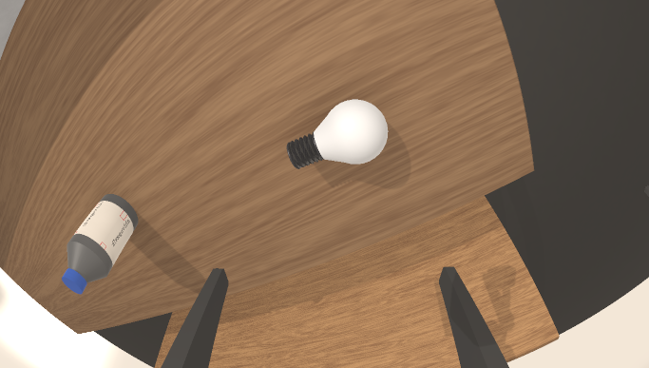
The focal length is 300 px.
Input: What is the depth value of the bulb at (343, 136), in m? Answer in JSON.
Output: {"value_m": 0.218}
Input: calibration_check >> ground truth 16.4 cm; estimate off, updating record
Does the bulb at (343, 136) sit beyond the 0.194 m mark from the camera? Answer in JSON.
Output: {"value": false}
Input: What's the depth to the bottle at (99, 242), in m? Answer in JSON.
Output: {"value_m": 0.199}
